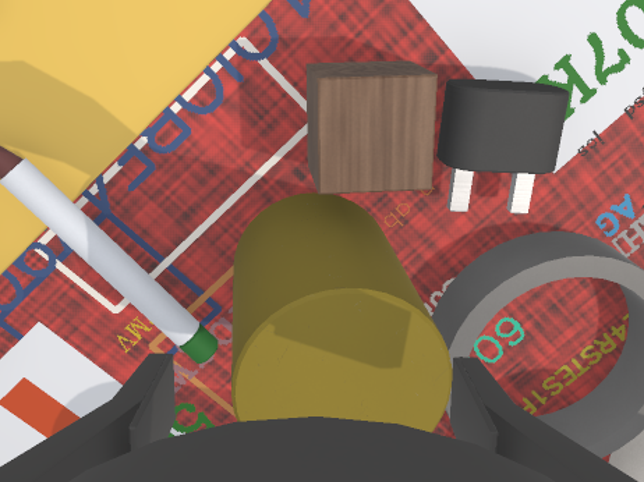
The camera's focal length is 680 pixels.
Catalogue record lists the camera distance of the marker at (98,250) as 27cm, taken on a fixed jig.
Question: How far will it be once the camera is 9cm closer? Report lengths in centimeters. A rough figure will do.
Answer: 18cm

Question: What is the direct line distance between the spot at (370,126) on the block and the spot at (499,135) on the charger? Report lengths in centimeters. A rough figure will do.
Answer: About 5cm

